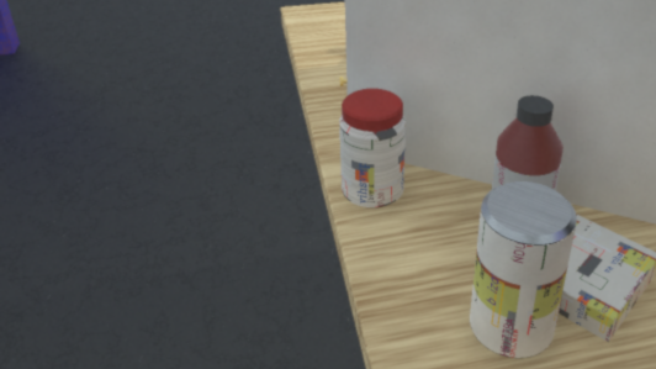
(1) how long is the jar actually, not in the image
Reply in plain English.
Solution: Roughly 114 mm at its longest.
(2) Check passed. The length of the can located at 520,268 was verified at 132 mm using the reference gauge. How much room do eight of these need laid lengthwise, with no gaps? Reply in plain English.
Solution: Going by the figure you gave, it's 1056 mm.
